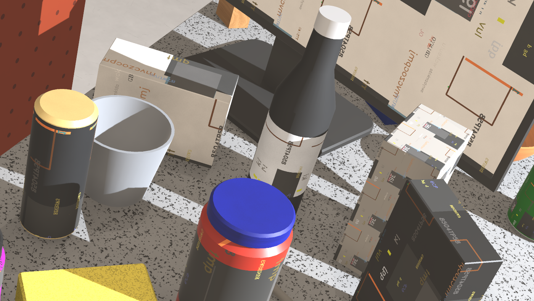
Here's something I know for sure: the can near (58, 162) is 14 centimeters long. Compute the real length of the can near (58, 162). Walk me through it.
True size ≈ 14.0 cm (your figure)
Answer: 14.0 cm
